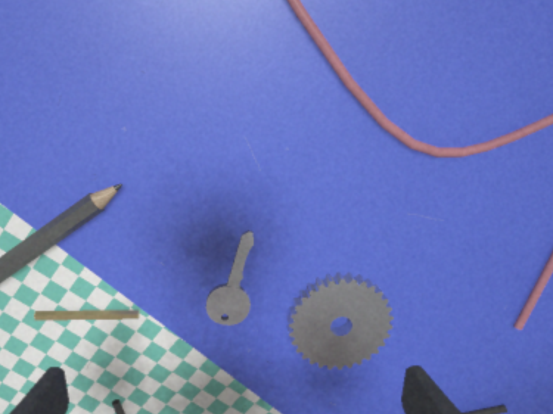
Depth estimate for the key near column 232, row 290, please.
~23.1 centimeters
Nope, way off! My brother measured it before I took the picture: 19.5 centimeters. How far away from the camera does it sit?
19.5 centimeters
